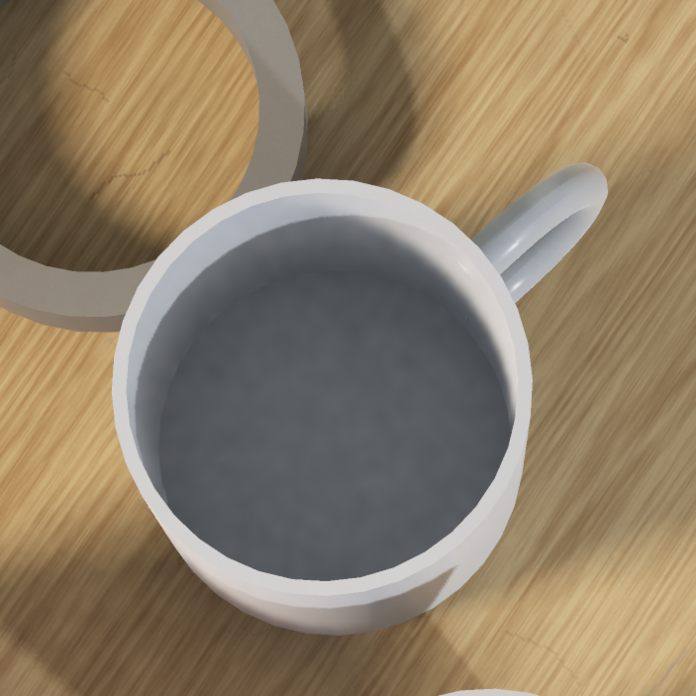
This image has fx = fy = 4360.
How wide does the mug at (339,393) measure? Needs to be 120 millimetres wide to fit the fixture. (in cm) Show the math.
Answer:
Depth ≈ 90.9 cm
Opposite edges: (130, 304), (529, 423)
Apparent span = √((529 − 130)² + (423 − 304)²) = 416 px
Real span = depth × apparent span ÷ focal length = 90.9 × 416 ÷ 4360 = 8.7 cm
